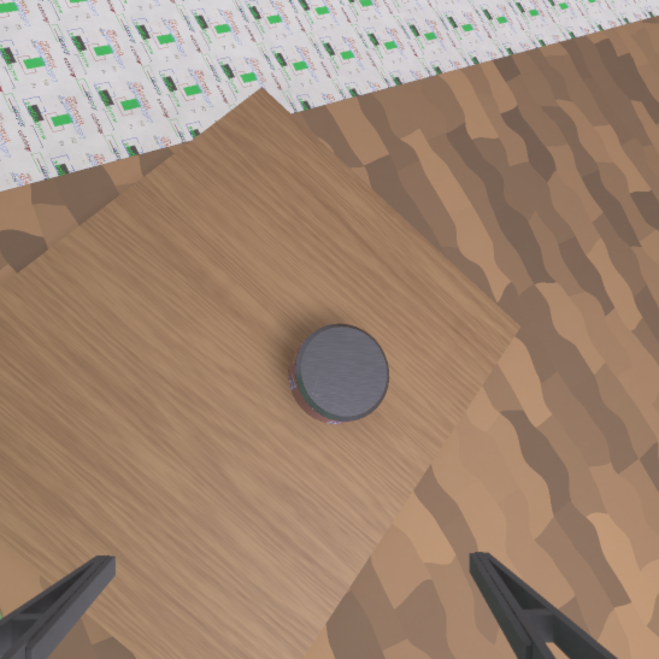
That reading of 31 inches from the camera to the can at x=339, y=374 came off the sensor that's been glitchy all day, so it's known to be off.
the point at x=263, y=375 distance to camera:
16.6 inches
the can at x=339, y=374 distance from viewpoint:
16 inches
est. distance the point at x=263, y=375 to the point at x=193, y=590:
6.9 inches
